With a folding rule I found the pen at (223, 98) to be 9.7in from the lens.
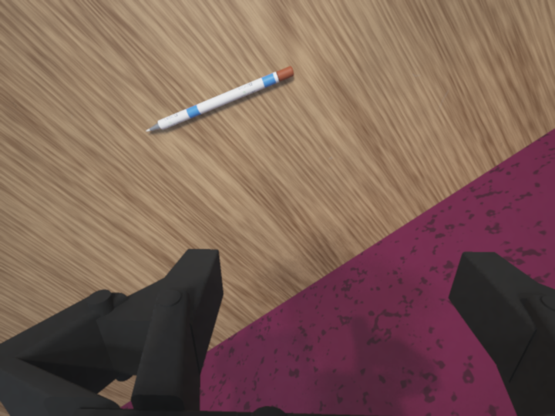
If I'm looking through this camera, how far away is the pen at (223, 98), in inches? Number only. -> 9.7
